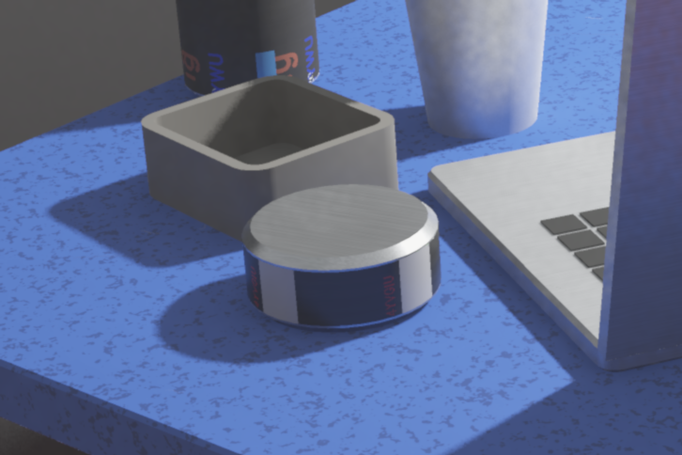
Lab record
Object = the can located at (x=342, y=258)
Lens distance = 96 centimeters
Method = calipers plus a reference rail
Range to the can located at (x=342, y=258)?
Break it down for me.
Distance ≈ 96.0 cm (given)
No estimate is needed, so the answer is 96.0 cm.
